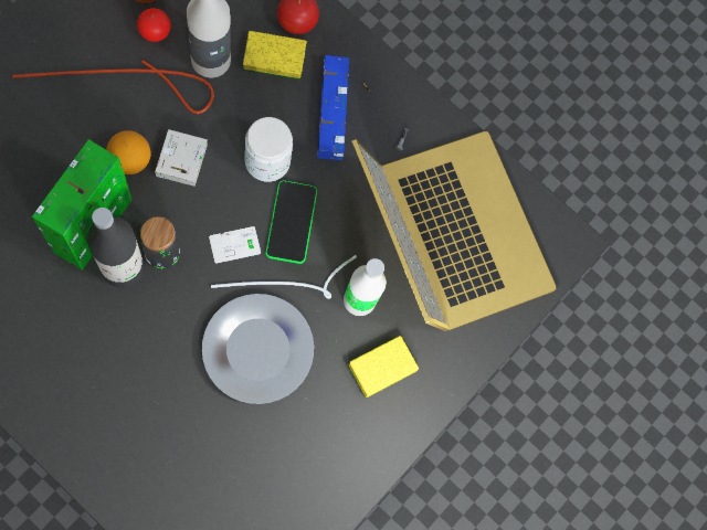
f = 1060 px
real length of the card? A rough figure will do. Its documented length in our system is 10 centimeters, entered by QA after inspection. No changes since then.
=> 10 centimeters.
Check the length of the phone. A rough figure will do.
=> 18 centimeters.
